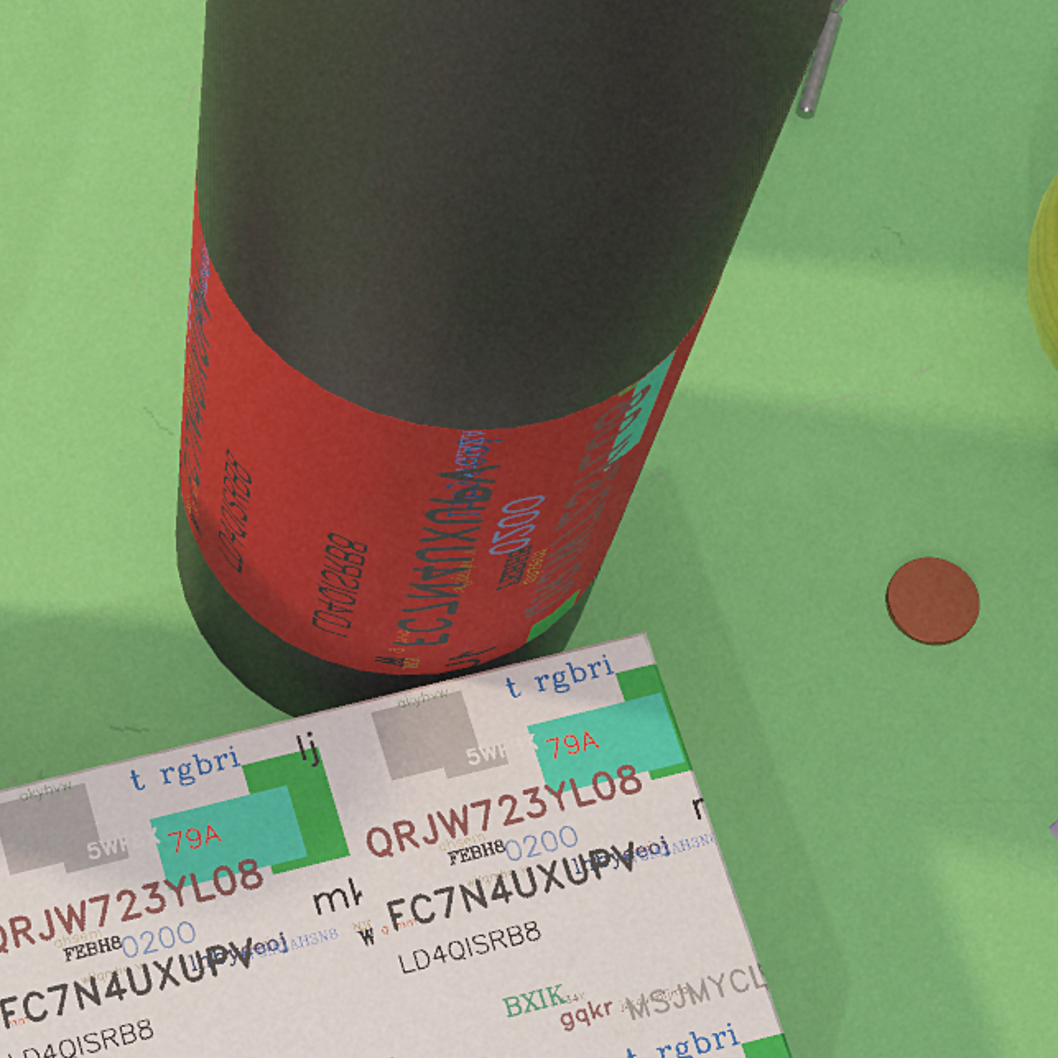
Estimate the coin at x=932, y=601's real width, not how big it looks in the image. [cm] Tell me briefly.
For the coin at x=932, y=601, the width is 2 centimetres.
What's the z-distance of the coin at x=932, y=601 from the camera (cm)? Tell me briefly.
Relative to the camera, the coin at x=932, y=601 sits at a depth of 63.3 centimetres.
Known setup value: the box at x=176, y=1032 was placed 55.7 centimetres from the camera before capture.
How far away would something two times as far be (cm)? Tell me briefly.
That comes to 111.4 centimetres.
